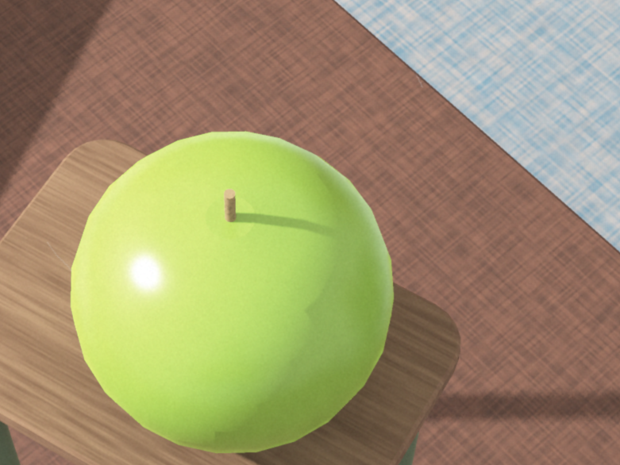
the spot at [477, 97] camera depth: 65 inches
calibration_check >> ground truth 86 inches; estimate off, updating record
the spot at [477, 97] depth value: 86 inches
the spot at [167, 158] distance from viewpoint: 20 inches
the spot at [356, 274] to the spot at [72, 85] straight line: 17 inches
